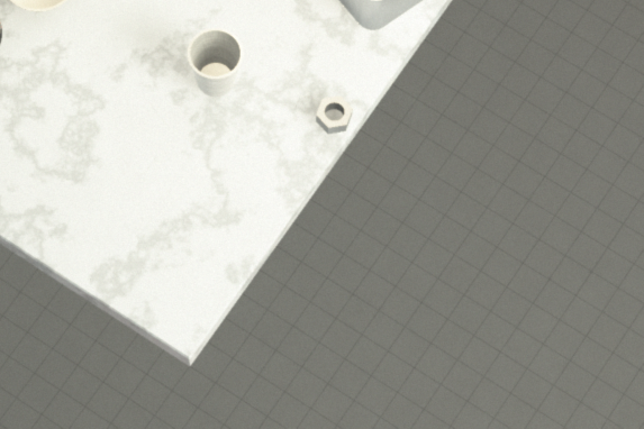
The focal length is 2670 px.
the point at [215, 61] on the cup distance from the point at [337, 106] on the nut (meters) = 0.16
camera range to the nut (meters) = 3.21
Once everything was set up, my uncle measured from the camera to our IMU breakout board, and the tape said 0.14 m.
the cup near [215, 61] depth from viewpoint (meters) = 3.24
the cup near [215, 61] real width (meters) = 0.06
